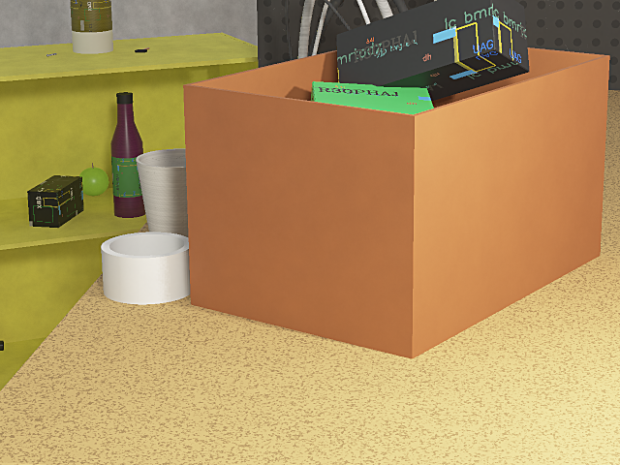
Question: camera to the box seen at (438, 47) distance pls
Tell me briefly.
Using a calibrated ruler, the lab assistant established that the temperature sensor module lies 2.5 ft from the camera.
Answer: 4.8 ft, roughly.

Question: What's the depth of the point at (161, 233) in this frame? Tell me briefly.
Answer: The depth is 5 ft.

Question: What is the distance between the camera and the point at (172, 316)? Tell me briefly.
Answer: Estimated at 4.6 ft.

